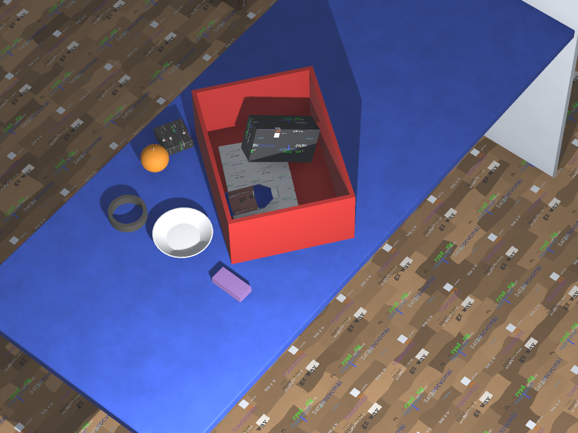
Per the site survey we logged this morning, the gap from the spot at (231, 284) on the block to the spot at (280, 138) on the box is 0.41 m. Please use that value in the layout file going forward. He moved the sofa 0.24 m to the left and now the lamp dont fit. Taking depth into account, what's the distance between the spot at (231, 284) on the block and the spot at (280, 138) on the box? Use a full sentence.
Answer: The distance from the spot at (231, 284) on the block to the spot at (280, 138) on the box is 0.41 m.
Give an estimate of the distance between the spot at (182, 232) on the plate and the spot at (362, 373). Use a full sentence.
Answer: Taking depth into account, the spot at (182, 232) on the plate and the spot at (362, 373) are 0.84 m apart.
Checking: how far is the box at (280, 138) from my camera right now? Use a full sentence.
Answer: Seen from the camera, the box at (280, 138) lies at a depth of 4.71 m.
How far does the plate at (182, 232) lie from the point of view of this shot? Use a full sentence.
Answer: Measured from the camera, the plate at (182, 232) is 4.7 m away.
